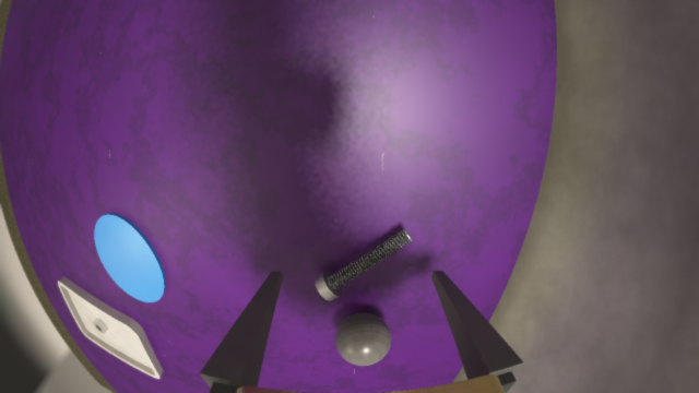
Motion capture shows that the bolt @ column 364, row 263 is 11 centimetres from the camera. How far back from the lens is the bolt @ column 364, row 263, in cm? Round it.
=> 11 centimetres
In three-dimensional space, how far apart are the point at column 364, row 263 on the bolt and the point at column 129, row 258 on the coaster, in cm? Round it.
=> 15 centimetres
